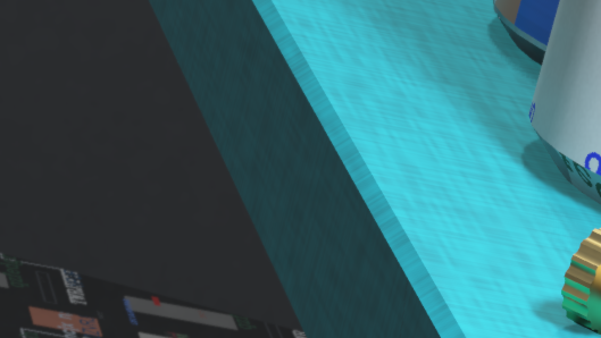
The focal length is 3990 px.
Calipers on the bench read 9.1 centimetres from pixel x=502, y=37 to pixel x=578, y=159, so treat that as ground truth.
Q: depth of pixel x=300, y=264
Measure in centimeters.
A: Approx. 55.7 centimetres
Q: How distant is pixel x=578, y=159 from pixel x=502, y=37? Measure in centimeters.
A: 9.1 centimetres
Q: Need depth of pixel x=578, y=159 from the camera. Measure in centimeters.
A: Approx. 54.5 centimetres
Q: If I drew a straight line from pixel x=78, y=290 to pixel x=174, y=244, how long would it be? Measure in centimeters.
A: Approx. 9.1 centimetres
